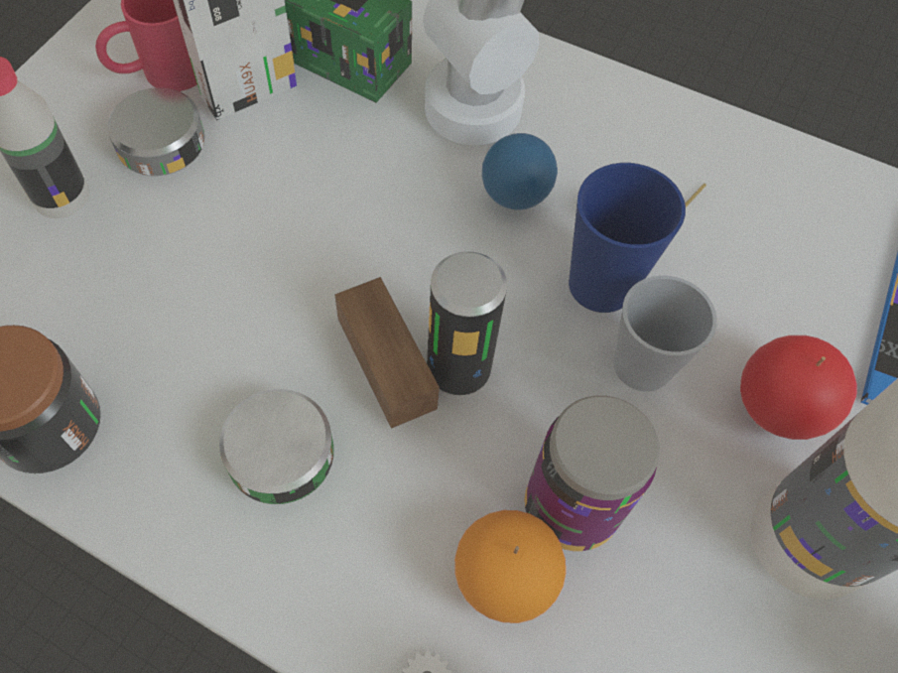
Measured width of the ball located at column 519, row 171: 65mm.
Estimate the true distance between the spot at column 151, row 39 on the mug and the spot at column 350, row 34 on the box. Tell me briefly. Straight line: 188mm.
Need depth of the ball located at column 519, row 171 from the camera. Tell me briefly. The camera is 735mm from the ball located at column 519, row 171.
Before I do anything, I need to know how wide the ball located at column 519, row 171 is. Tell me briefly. I'll go with the given 65mm.
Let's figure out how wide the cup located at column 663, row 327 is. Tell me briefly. 90mm
